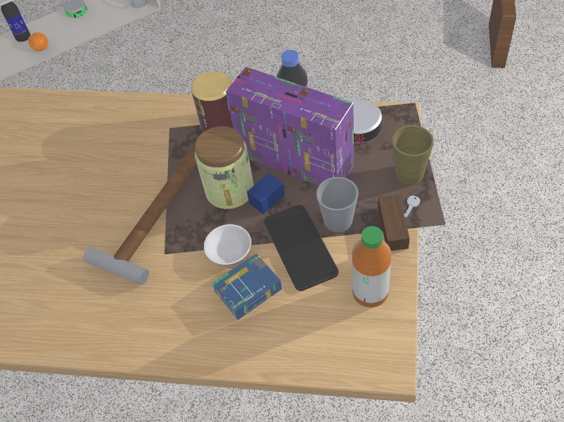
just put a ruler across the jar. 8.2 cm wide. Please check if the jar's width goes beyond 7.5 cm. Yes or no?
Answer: yes
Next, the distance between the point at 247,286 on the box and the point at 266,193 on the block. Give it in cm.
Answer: 17.6 cm
